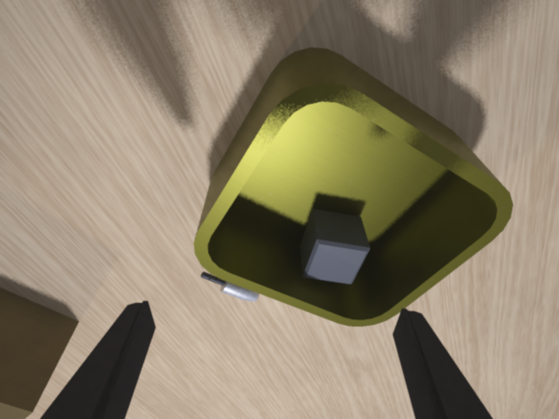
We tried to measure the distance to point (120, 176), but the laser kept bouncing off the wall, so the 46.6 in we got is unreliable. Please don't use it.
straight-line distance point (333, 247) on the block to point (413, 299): 1.7 in
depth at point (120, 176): 6.5 in
